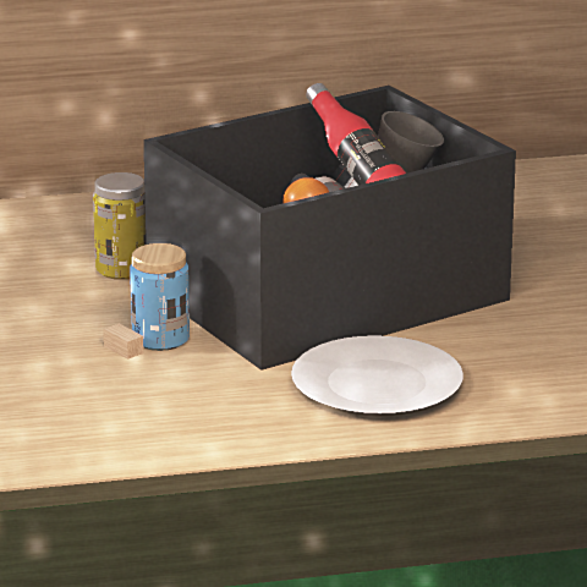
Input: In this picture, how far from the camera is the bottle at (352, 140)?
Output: ~3.29 metres
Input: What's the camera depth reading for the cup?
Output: ~3.34 metres
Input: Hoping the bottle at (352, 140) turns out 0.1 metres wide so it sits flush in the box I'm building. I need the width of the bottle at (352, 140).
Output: ~0.06 metres
